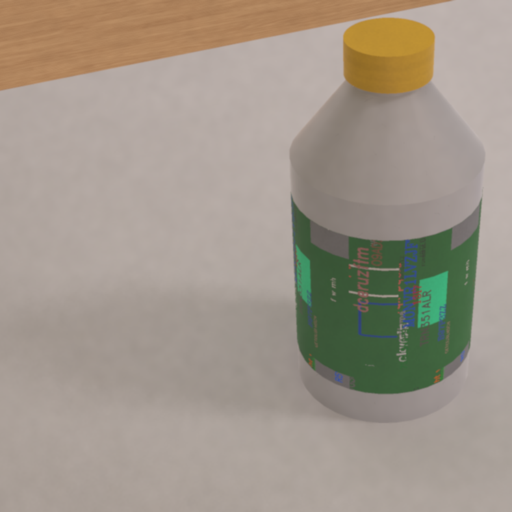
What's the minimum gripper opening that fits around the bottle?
65 mm
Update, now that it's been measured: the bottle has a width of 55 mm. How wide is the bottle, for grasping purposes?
55 mm
